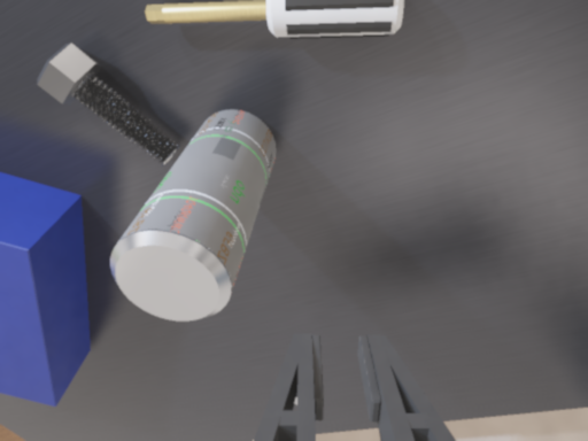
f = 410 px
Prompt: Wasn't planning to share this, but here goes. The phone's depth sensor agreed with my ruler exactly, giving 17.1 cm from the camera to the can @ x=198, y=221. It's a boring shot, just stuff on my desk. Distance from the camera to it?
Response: 17.1 cm

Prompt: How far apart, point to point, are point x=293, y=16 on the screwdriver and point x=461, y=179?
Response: roughly 15.3 cm

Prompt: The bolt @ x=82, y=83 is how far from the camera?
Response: roughly 24.3 cm

